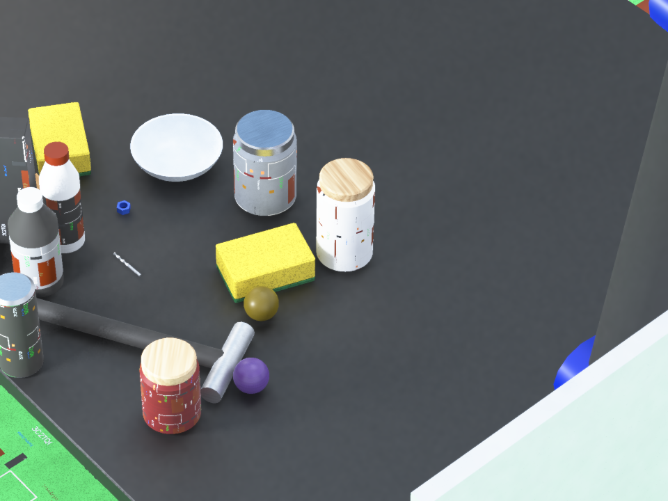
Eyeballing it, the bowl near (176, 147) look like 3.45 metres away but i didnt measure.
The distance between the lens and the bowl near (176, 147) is 2.91 metres.
